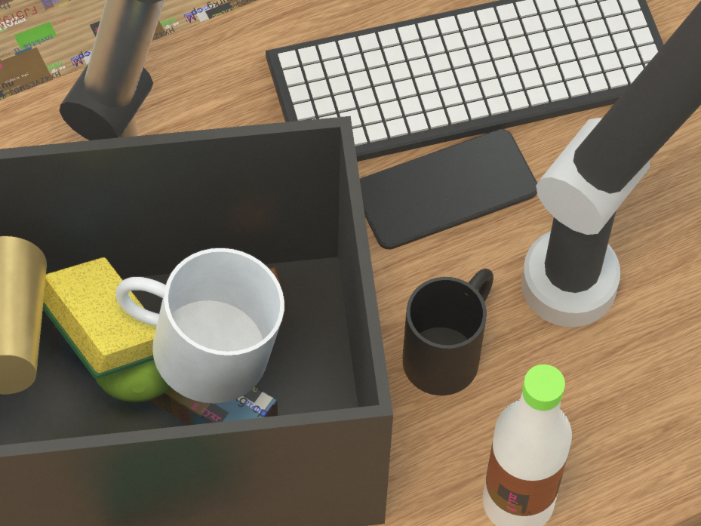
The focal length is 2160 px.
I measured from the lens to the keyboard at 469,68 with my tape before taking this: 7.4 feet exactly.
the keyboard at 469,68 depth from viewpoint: 7.4 feet
